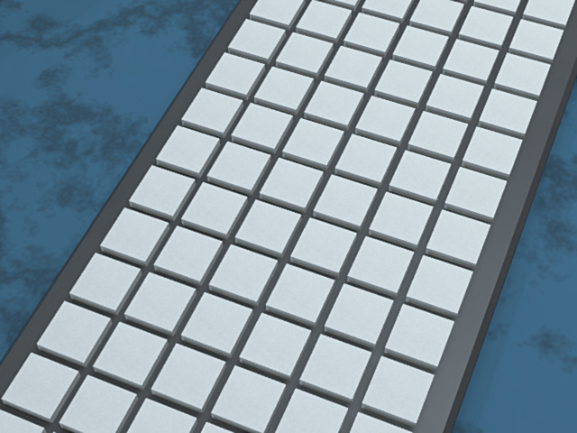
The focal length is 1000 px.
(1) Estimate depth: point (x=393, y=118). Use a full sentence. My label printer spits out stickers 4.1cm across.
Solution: The distance between the lens and point (x=393, y=118) is 34.3cm.
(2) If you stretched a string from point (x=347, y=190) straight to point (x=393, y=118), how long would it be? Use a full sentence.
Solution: The Euclidean distance from point (x=347, y=190) to point (x=393, y=118) measures 3.5cm.
